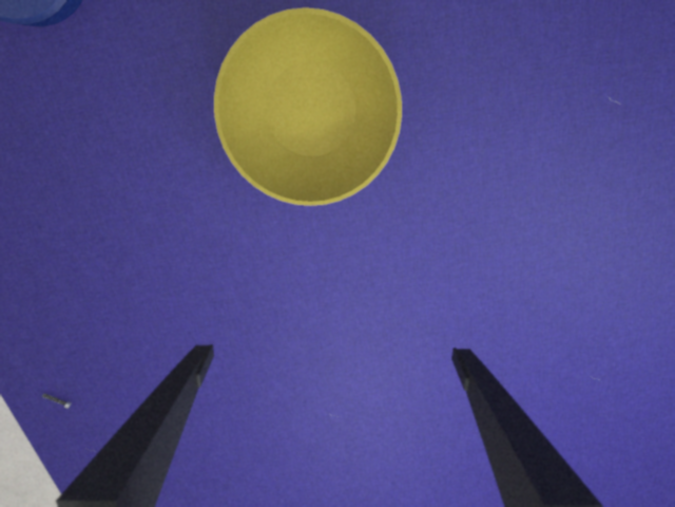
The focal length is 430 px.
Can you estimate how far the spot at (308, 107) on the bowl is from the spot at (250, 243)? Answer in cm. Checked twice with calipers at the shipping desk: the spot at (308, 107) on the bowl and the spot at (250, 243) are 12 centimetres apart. 12 centimetres
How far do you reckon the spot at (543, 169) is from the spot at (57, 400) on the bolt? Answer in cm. roughly 48.8 centimetres
